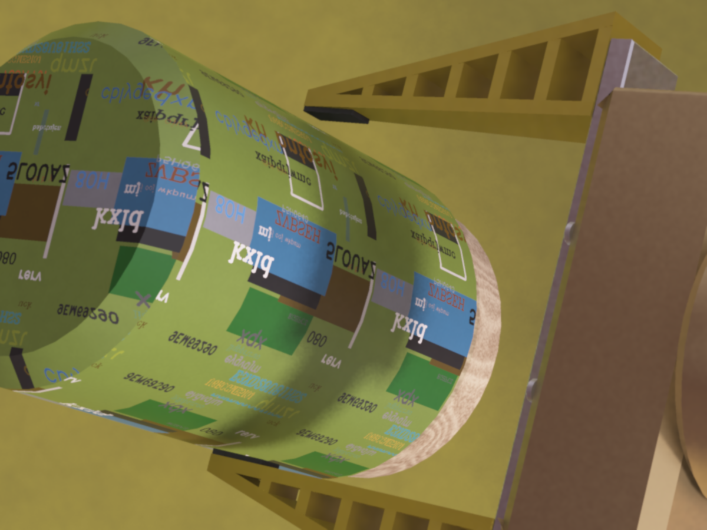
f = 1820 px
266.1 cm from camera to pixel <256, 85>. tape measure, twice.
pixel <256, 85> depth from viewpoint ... 266.1 cm.
